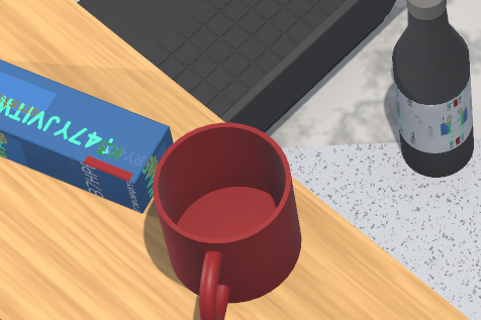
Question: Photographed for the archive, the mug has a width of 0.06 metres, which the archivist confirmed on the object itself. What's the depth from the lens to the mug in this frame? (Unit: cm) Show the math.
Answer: True size ~ 6.0 cm (your figure)
Opposite edges: (164, 240), (295, 206)
Size in the image = sqrt((295 - 164)**2 + (240 - 206)**2) = 135 px
Focal length ~ 2650 px
Distance = focal length * true size / size in the image = 2650 * 6.0 / 135 = 117.8 cm
